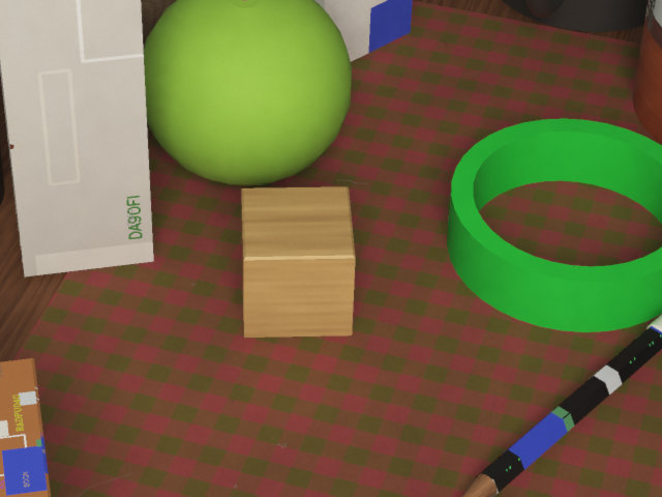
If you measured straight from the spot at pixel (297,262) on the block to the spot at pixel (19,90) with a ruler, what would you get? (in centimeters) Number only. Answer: 10.9
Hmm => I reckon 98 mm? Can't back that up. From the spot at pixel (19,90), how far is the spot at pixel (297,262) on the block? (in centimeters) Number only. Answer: 10.9
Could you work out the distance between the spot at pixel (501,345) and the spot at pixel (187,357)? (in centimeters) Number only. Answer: 10.9
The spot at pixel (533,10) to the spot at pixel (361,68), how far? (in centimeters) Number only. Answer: 7.4
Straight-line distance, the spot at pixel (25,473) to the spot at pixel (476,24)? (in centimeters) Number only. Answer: 36.4
